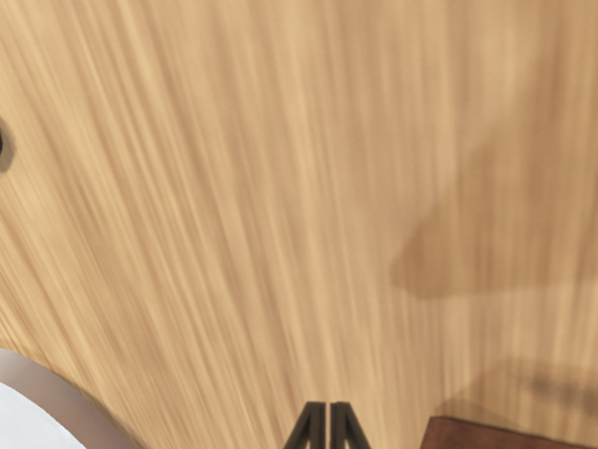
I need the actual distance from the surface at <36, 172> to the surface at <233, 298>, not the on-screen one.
A string stretched from the surface at <36, 172> to the surface at <233, 298> would measure 5.7 centimetres.

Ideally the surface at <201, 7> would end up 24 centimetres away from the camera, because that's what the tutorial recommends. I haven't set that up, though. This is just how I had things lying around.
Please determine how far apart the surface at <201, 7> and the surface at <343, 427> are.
Measured in 3D, the distance from the surface at <201, 7> to the surface at <343, 427> is 7.4 centimetres.

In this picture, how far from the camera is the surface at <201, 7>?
The camera sees the surface at <201, 7> at a depth of 9.4 centimetres.

